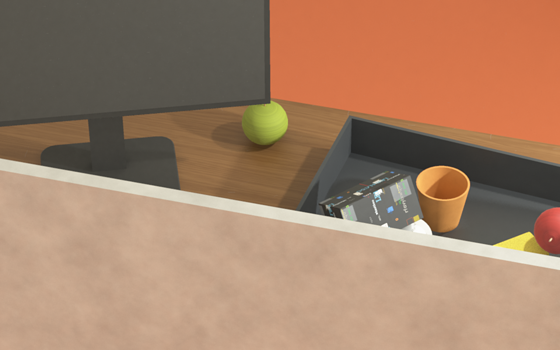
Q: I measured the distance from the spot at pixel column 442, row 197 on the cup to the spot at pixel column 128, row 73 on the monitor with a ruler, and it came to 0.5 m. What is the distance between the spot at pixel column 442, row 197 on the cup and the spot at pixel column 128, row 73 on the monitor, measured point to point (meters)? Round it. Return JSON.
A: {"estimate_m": 0.5}
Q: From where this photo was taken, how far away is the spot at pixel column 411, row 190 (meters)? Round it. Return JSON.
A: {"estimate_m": 2.6}
